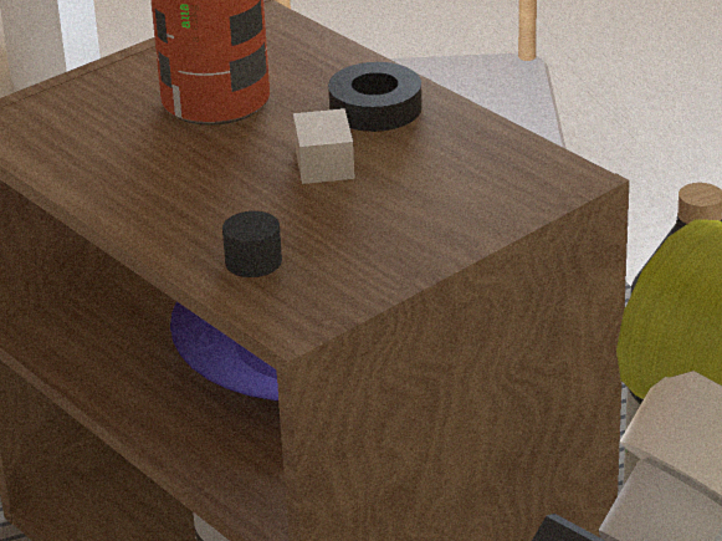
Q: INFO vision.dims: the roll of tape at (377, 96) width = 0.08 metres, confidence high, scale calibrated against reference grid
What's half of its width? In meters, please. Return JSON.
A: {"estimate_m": 0.04}
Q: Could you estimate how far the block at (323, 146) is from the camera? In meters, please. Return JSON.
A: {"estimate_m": 1.7}
